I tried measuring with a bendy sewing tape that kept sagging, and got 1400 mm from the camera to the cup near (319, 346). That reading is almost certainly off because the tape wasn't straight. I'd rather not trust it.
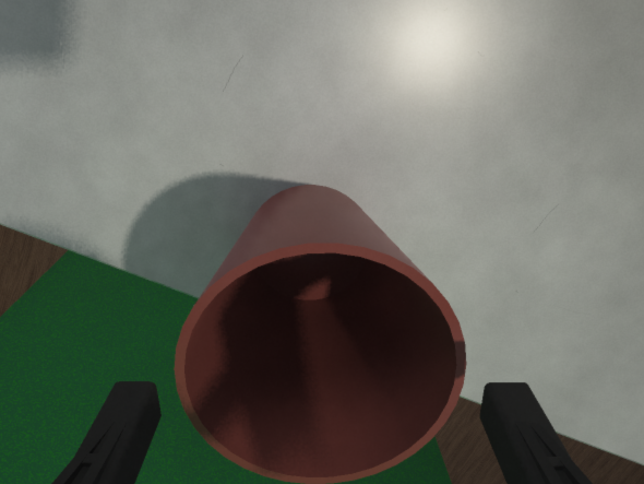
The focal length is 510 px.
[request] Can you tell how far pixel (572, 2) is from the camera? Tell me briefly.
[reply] About 217 mm.
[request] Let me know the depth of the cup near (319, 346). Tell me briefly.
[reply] Its depth is about 227 mm.
